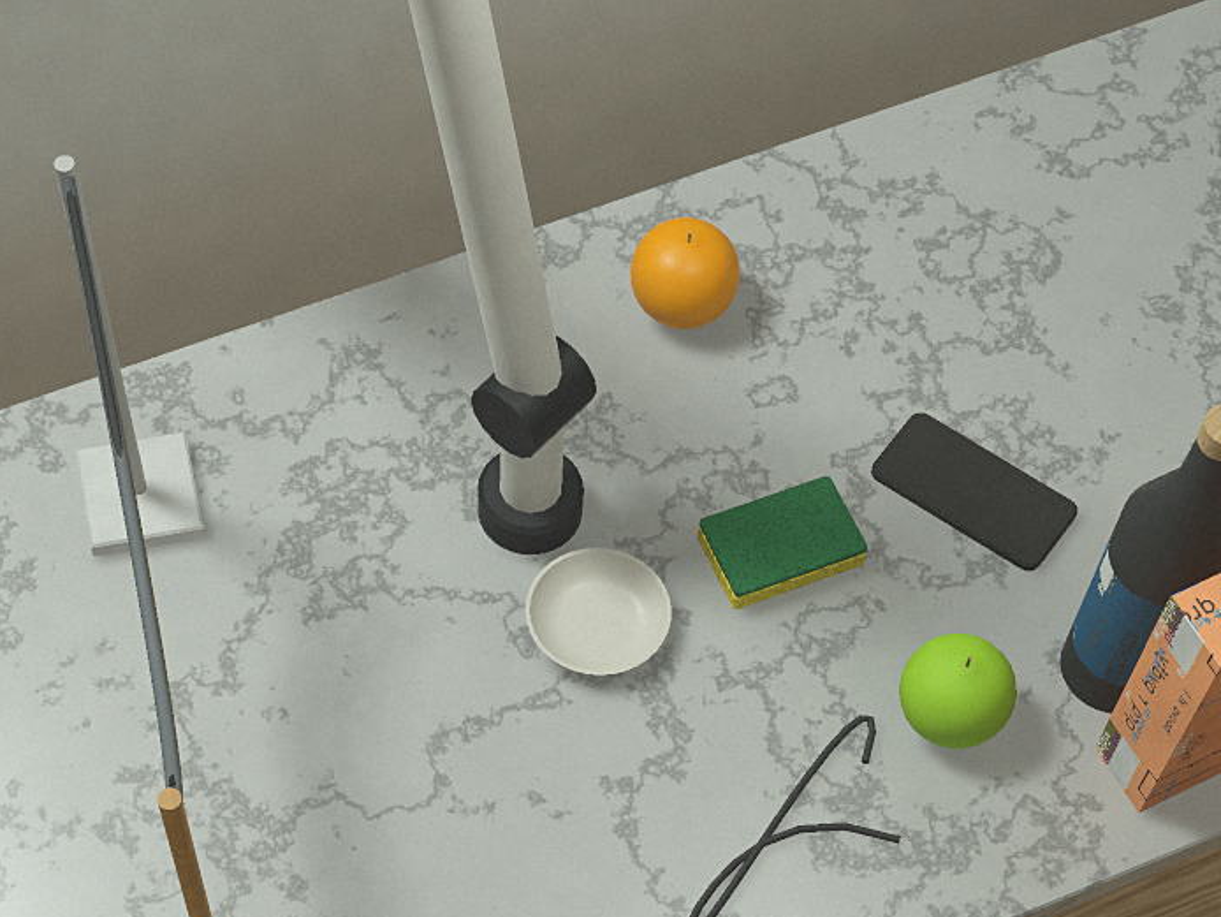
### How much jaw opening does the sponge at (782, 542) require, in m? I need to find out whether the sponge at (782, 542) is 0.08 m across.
0.07 m or so.

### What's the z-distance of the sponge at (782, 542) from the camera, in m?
That's 1.76 m.

